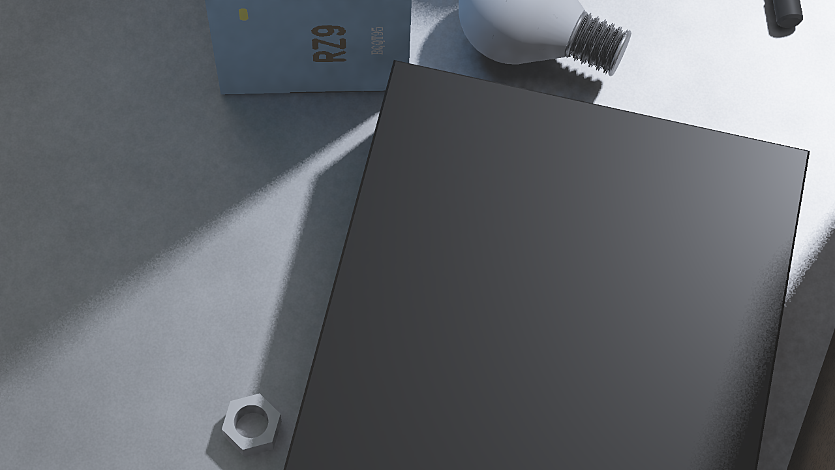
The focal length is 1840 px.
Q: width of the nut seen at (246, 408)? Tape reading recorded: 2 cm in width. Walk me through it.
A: True span = 2.0 cm (from the question)
So the width is 2.0 cm.
